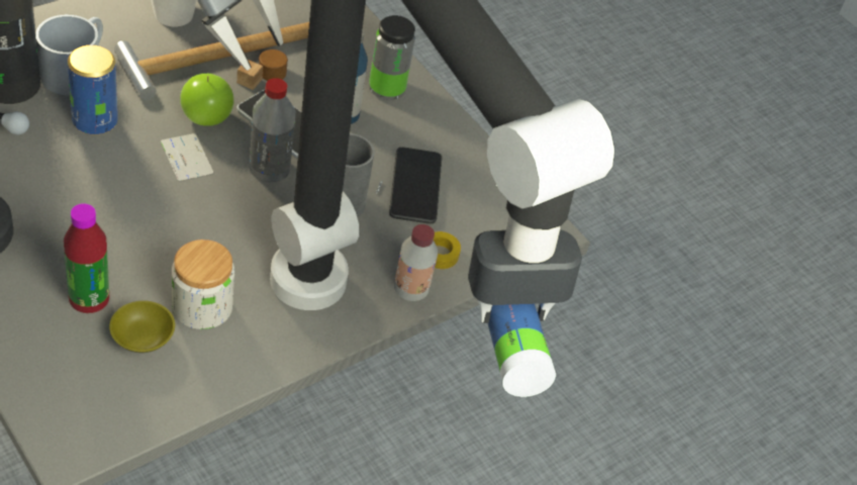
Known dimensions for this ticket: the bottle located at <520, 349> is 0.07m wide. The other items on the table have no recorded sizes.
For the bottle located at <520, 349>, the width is 0.07m.
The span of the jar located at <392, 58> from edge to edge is 0.08m.
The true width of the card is 0.07m.
